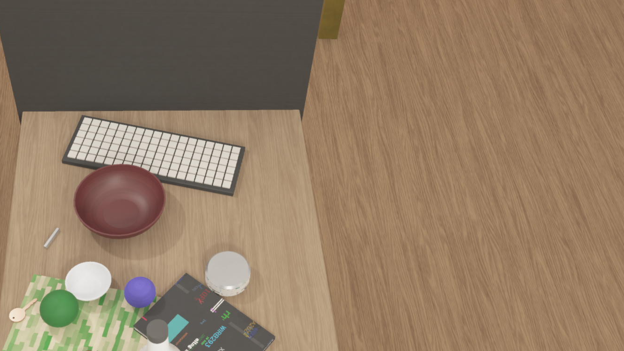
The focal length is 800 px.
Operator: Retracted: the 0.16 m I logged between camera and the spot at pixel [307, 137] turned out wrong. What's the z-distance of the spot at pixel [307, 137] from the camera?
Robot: Roughly 2.75 m.
